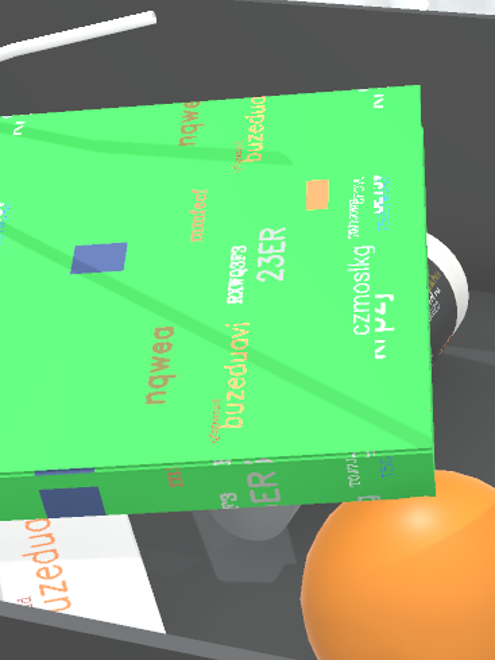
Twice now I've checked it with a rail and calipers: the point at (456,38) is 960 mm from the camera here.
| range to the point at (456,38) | 960 mm |
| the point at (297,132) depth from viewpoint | 799 mm |
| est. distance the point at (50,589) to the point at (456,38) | 412 mm |
